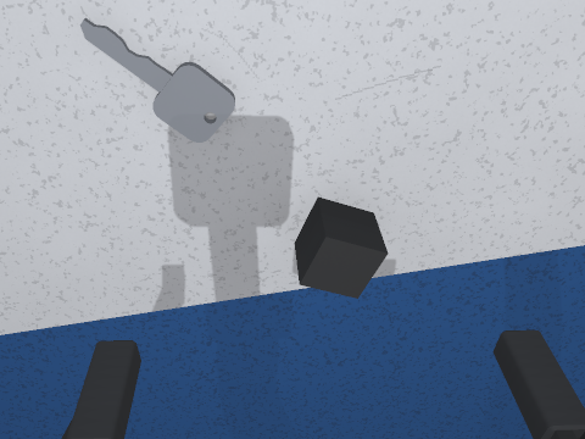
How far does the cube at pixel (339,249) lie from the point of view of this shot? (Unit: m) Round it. About 0.17 m.
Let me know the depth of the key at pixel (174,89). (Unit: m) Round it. About 0.15 m.
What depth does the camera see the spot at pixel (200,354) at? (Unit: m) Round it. About 1.31 m.
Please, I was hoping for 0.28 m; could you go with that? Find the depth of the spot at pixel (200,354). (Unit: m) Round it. About 1.31 m.
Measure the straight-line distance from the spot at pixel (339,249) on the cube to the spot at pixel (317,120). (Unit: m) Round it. About 0.04 m.
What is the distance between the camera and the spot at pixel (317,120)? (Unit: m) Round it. About 0.16 m.
